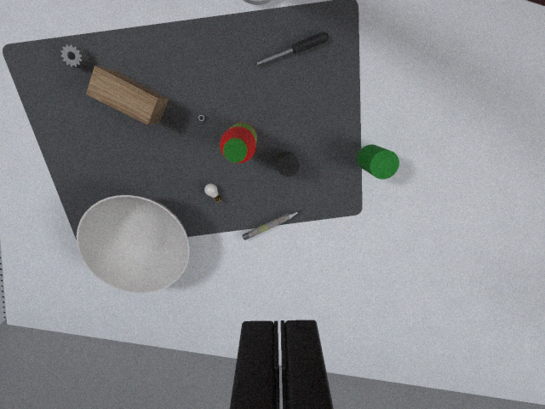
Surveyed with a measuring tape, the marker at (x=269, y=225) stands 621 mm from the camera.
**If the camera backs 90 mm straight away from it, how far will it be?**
711 mm

